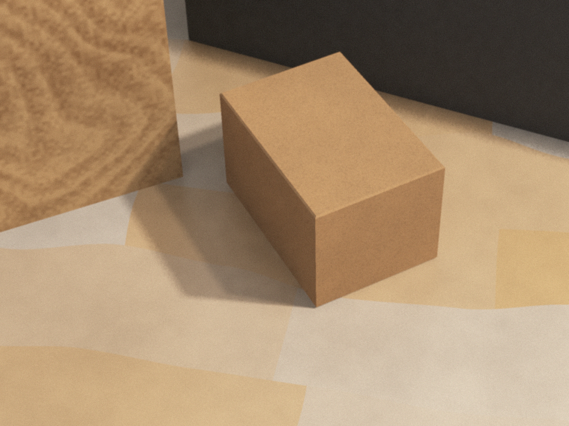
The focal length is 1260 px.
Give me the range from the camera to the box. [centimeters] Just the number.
53.7

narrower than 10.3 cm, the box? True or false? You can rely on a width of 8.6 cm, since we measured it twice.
true

